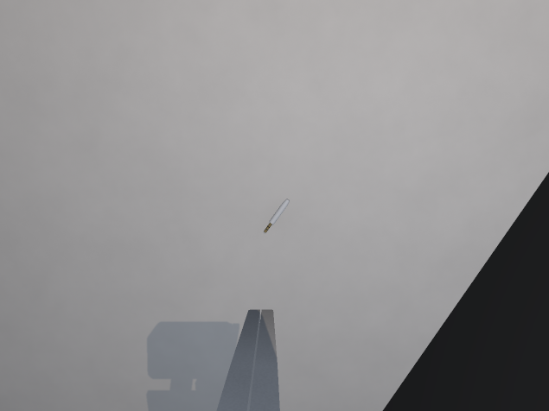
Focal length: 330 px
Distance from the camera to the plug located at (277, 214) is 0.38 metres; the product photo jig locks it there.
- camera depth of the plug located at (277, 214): 0.38 metres
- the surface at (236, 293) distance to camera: 0.411 metres
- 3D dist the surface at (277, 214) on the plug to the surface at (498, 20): 0.303 metres
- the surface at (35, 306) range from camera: 0.412 metres
